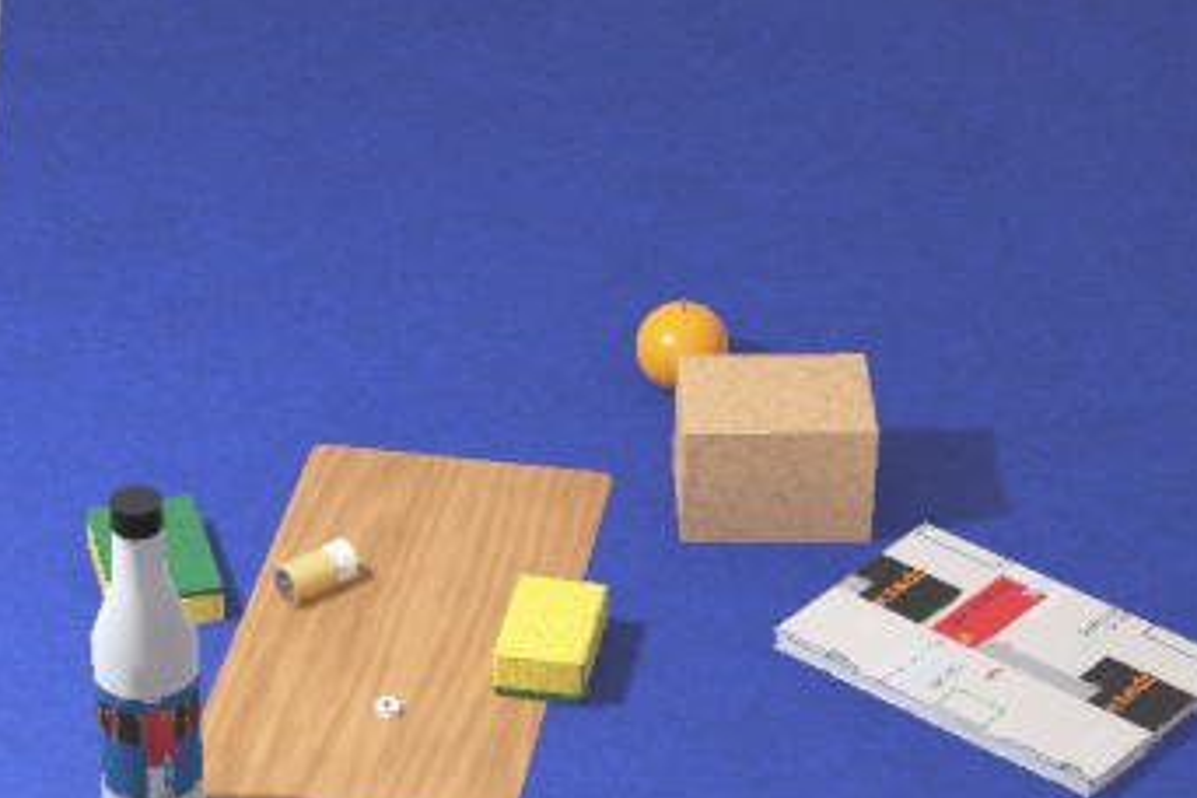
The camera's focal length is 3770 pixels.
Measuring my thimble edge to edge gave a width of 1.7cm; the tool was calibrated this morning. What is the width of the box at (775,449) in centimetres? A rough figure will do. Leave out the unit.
13
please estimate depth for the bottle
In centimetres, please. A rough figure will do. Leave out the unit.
214
